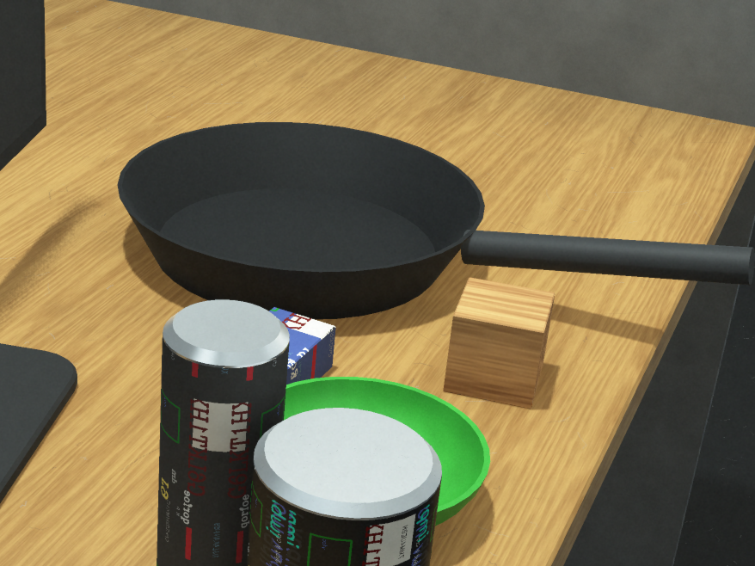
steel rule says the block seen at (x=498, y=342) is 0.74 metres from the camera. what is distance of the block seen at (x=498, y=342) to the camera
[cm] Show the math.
Depth = 74.0 cm (given)
Answer: 74.0 cm
